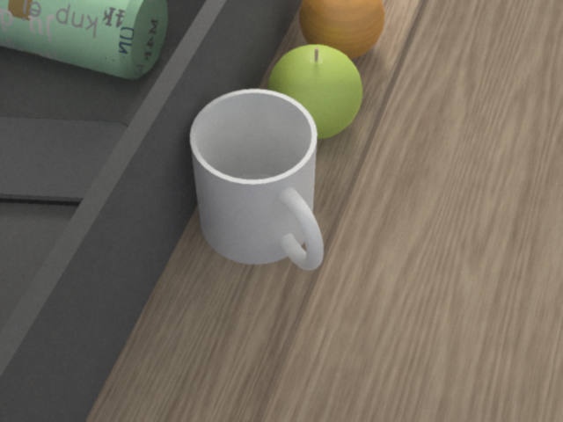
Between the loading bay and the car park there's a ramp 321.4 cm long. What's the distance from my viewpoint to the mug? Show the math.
Physical size ≈ 10.8 cm
Opposite edges: (250, 90), (261, 263)
Apparent size = √((261 − 250)² + (263 − 90)²) = 173 px
Focal length ≈ 870 px
Depth = focal length × physical size ÷ apparent size = 870 × 10.8 ÷ 173 = 54.3 cm
